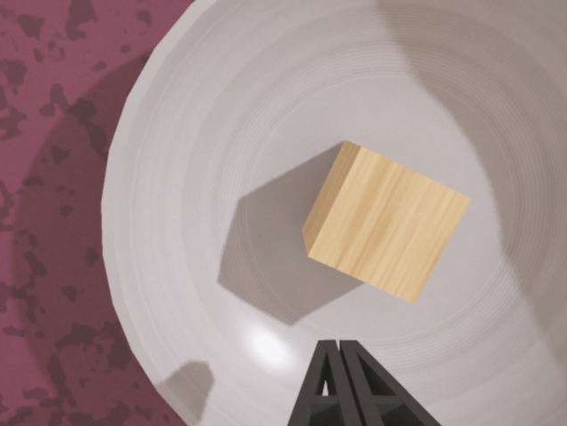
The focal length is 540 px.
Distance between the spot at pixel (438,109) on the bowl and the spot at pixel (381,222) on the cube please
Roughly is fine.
0.05 m

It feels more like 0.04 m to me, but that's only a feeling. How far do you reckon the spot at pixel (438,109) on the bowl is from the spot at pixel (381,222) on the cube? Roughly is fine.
0.05 m

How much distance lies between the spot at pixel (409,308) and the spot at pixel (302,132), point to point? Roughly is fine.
0.06 m

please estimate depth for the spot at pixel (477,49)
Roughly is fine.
0.15 m

